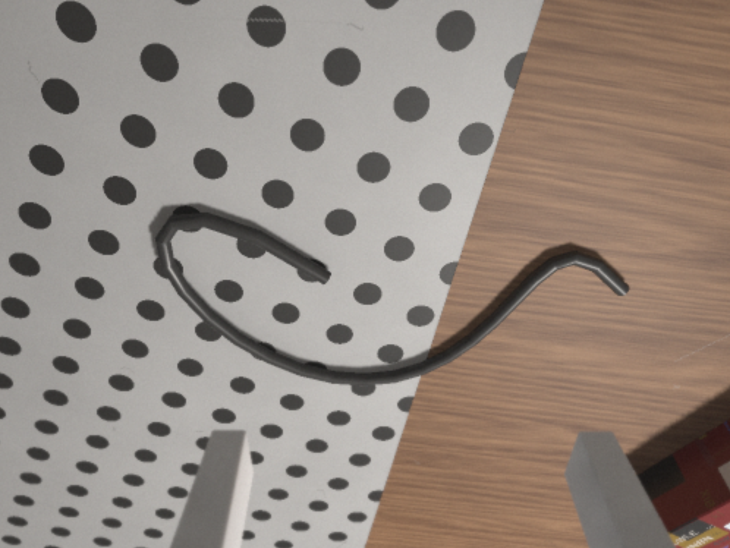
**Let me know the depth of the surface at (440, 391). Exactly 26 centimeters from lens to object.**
26 centimeters

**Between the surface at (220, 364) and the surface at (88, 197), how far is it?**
Roughly 8.9 centimeters

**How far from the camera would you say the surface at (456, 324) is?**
Roughly 23.6 centimeters

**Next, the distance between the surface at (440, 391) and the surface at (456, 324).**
Roughly 4.1 centimeters

